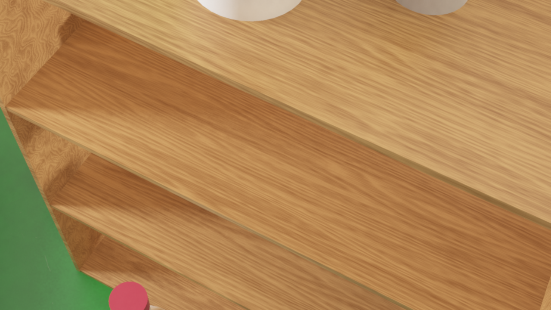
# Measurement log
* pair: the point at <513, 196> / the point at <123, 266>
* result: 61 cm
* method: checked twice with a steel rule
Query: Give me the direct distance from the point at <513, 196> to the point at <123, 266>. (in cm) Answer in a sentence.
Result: The direct distance between the point at <513, 196> and the point at <123, 266> works out to 61 cm.
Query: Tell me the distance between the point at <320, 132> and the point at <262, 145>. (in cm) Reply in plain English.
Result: Straight-line distance, the point at <320, 132> to the point at <262, 145>: 5 cm.
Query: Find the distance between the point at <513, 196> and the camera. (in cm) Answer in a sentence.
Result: In camera coordinates, the point at <513, 196> has a depth of 36.1 cm.
